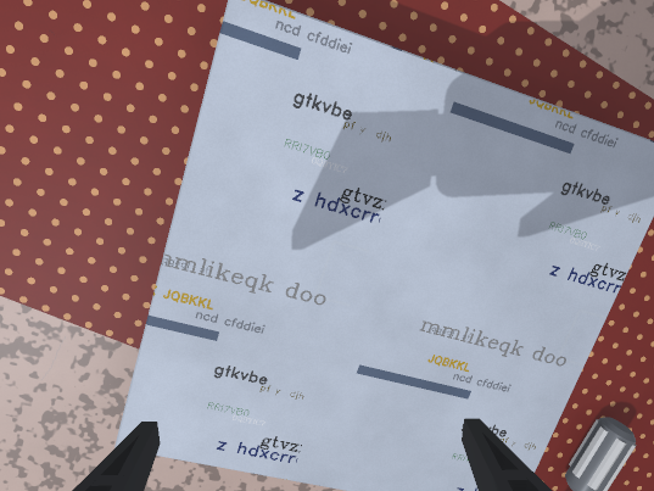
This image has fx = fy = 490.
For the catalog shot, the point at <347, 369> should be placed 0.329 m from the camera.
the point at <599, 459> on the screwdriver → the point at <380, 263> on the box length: 0.2 m
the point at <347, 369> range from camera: 0.238 m
